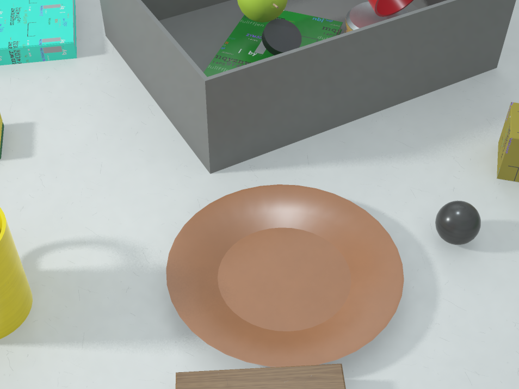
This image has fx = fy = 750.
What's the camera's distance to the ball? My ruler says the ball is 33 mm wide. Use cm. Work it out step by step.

True span = 3.3 cm (your figure)
Edges: (435, 222), (480, 222)
Span in pixels = 480 - 435 = 45 px
Depth = focal length * true span / span in pixels = 750 * 3.3 / 45 = 55.0 cm
